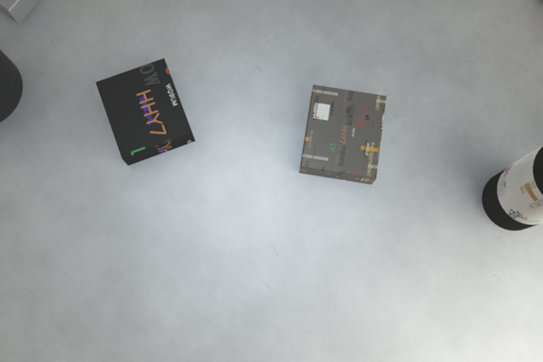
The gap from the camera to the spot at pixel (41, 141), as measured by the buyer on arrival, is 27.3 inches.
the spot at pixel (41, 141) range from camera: 27.3 inches
